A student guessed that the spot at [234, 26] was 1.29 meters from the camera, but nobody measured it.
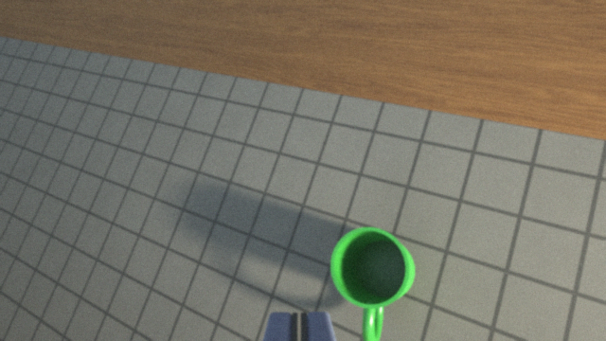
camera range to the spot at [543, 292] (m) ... 0.33
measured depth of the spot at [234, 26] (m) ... 1.66
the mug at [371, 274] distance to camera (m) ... 0.38
